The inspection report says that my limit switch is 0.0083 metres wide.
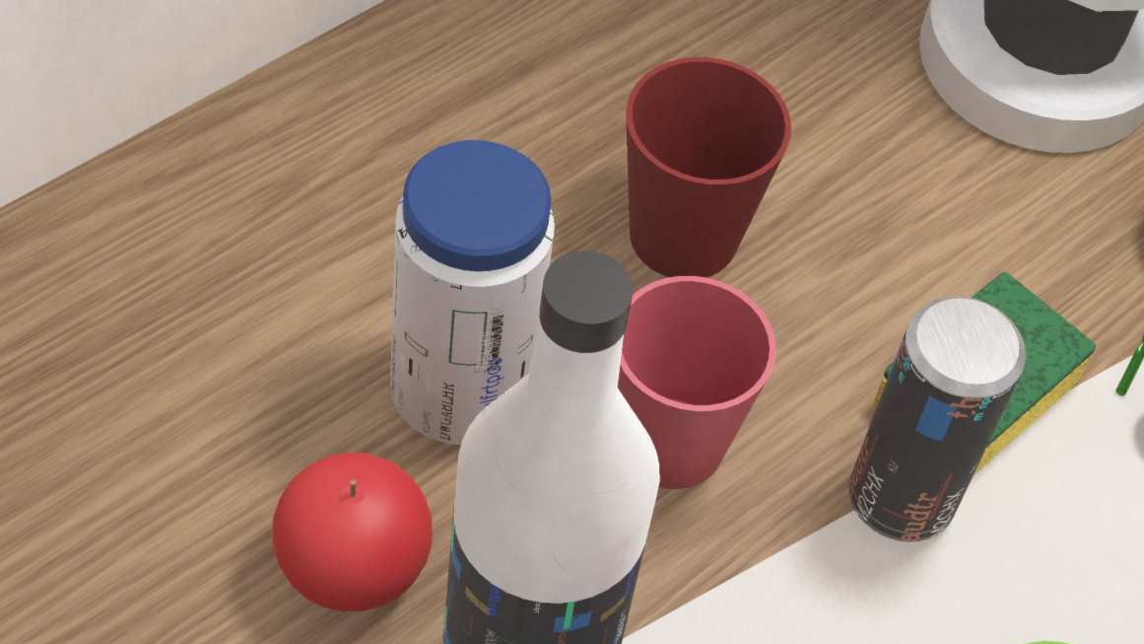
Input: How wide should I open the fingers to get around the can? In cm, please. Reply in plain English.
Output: About 5.2 cm across.
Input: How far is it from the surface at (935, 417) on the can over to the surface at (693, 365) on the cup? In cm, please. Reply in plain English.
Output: I'd say 14.3 cm.
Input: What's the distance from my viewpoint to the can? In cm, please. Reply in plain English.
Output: It's about 91.6 cm away.
